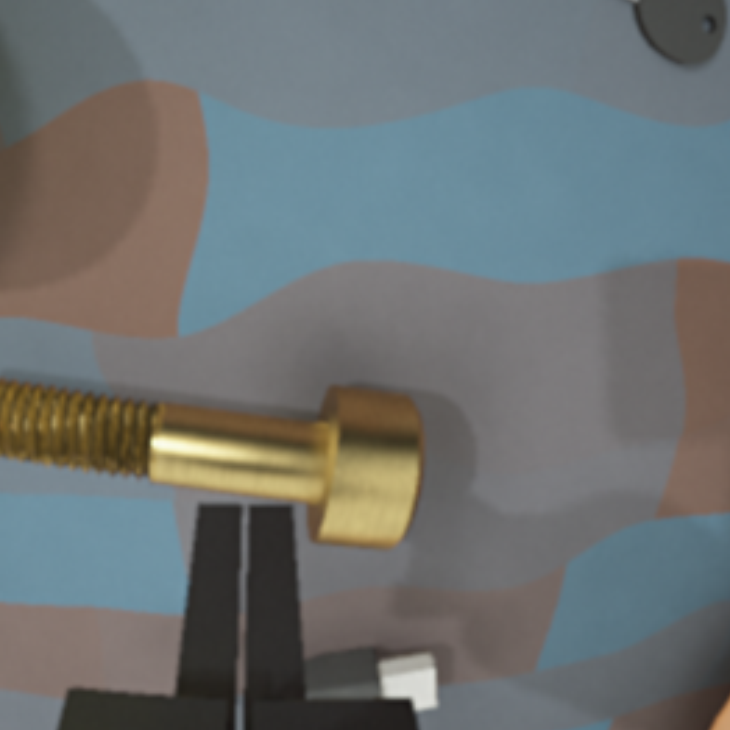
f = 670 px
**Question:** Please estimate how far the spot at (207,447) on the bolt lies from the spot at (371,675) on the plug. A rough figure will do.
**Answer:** Roughly 8 cm.

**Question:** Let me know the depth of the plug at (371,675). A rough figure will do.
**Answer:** Around 16 cm.

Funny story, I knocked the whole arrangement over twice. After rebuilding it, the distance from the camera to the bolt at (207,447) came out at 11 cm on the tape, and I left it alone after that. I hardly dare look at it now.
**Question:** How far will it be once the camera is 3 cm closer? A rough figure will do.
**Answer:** It works out to 8 cm.

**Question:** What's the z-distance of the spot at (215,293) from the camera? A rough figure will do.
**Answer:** The camera is 12 cm from the spot at (215,293).

